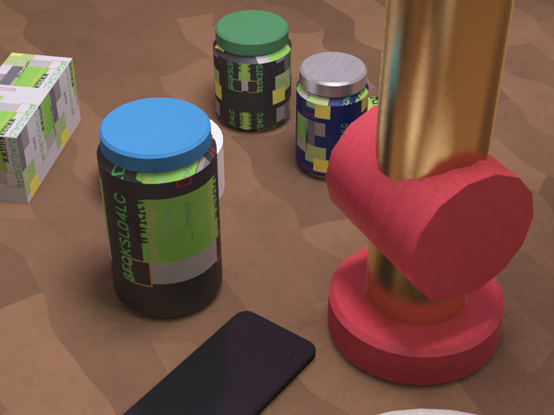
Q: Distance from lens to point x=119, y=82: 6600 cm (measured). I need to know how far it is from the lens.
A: About 104.1 cm, going by the photo. Is 6600 cm a typo?
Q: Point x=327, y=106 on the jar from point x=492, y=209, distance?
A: 25 cm
